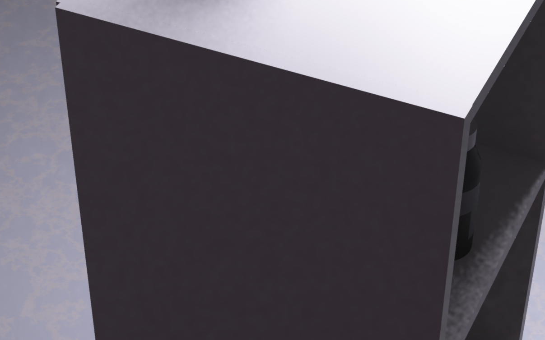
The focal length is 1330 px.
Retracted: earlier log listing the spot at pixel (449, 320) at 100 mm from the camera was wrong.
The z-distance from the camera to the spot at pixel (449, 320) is 891 mm.
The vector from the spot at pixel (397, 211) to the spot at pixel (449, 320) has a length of 157 mm.
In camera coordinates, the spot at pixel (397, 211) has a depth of 762 mm.
